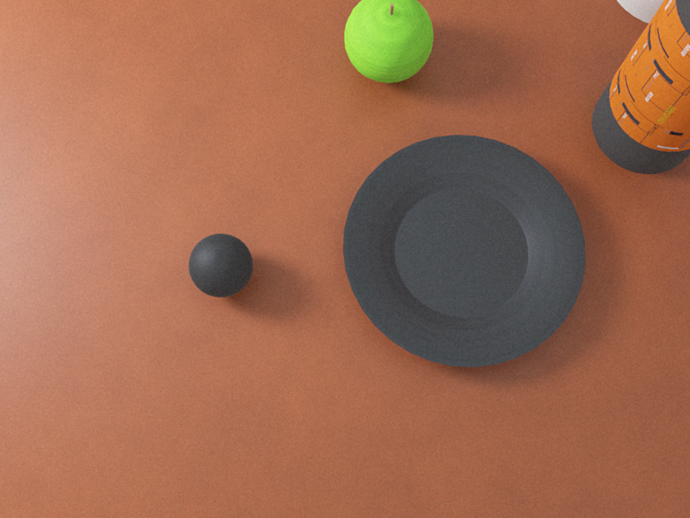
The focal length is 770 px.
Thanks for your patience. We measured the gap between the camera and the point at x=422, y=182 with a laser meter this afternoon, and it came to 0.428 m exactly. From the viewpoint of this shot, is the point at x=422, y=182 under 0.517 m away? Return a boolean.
true
